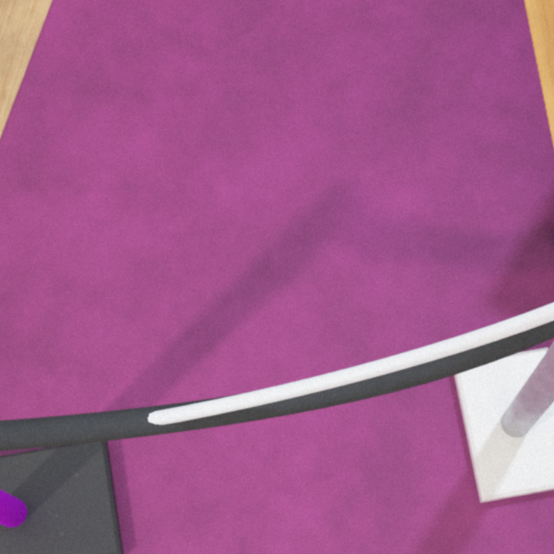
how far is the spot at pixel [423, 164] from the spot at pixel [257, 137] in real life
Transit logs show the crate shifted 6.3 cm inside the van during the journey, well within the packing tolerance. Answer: 10.6 cm
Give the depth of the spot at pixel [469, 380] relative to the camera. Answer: 84.4 cm
